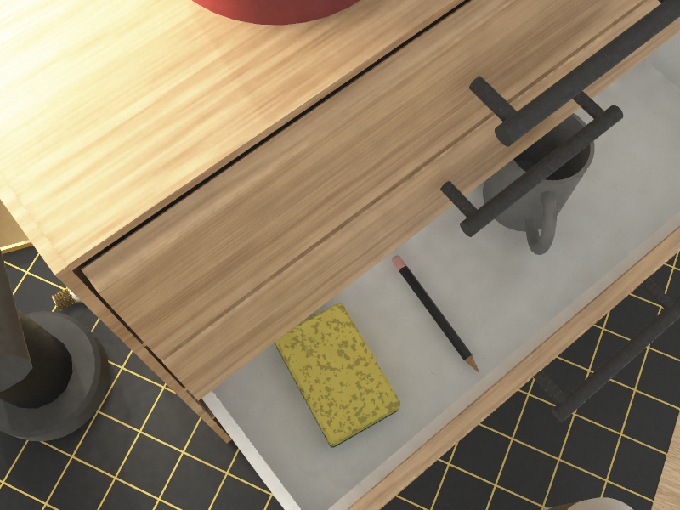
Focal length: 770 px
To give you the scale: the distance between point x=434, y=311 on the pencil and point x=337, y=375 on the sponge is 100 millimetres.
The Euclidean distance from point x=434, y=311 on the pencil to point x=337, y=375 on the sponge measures 100 millimetres.
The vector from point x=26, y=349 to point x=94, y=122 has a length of 303 millimetres.
